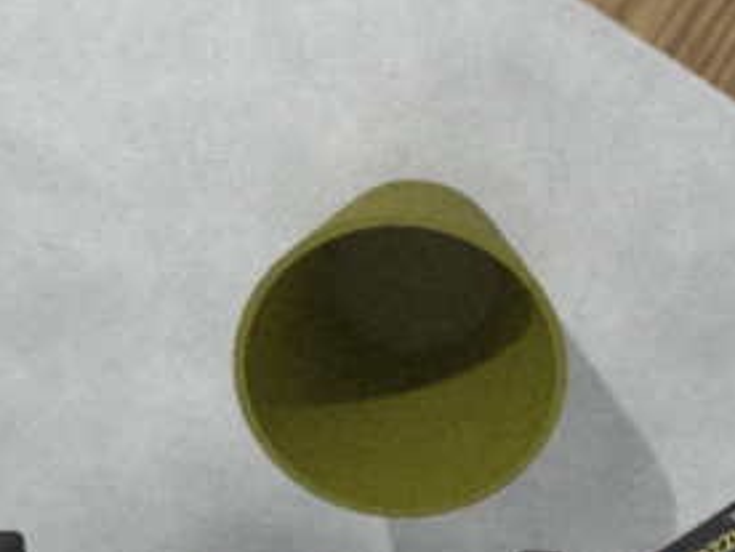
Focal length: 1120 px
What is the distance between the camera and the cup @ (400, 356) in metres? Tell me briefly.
0.379 metres, roughly.
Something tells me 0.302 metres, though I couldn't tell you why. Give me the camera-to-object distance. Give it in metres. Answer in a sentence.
The cup @ (400, 356) sits about 0.379 metres away.
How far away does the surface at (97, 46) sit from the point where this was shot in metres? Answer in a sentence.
It's roughly 0.36 metres from the lens.
